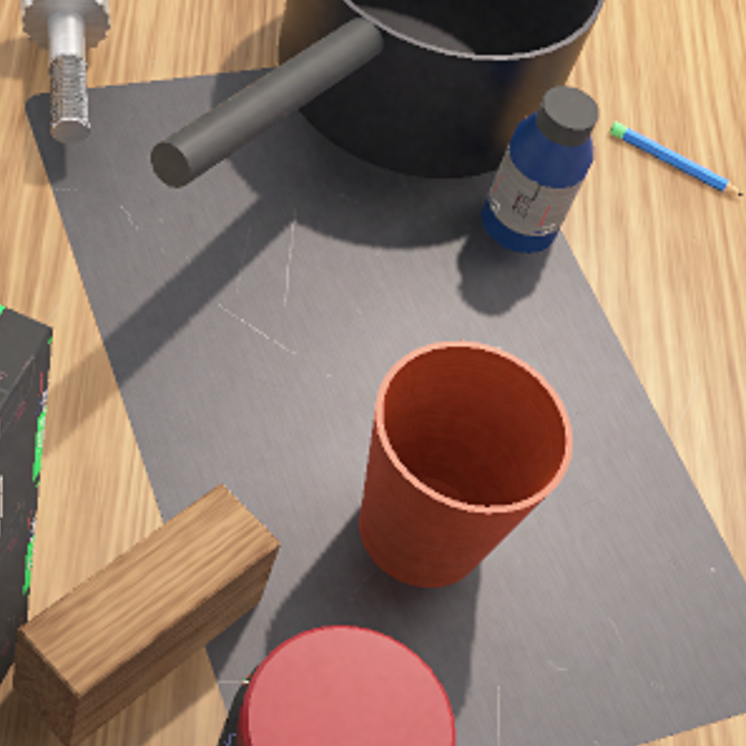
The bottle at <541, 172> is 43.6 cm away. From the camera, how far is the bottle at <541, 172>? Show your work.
Distance from the camera: about 43.6 cm (your figure)
No estimate is needed, so the answer is 43.6 cm.
